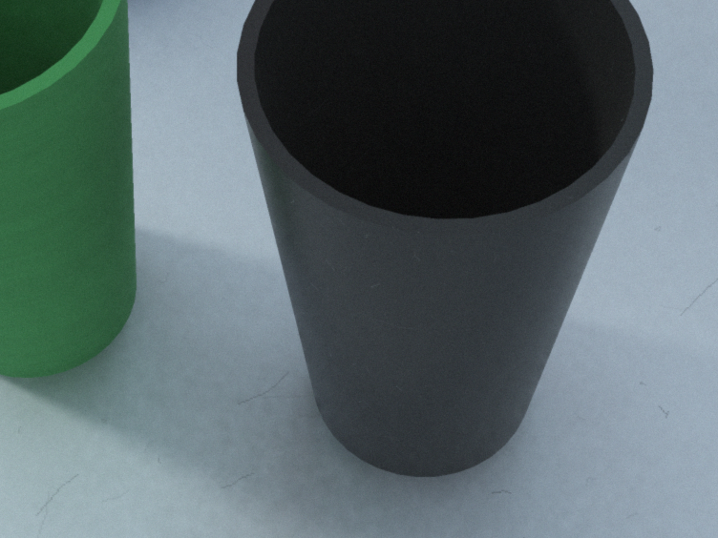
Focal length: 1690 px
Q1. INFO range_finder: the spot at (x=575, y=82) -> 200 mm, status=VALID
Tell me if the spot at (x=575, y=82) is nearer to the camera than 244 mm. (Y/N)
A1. Y

